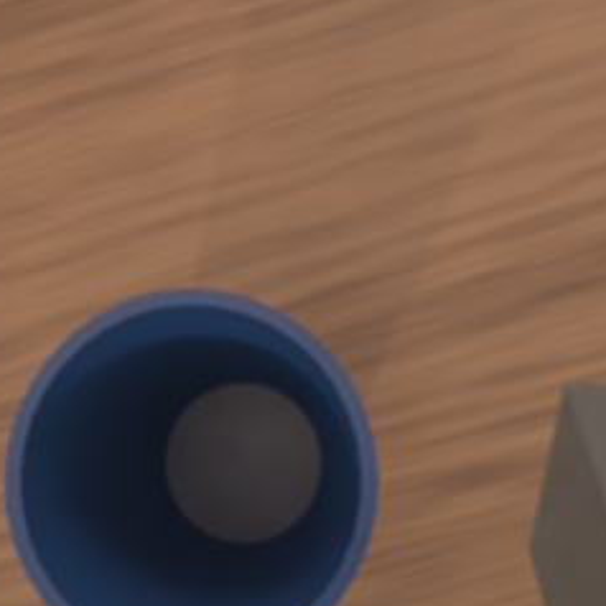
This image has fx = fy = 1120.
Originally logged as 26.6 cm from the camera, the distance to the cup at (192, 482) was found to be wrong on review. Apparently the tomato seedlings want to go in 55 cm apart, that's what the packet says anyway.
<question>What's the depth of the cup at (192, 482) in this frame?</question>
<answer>It's roughly 30.4 cm from the lens.</answer>
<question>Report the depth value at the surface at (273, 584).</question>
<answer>24.1 cm from the camera.</answer>
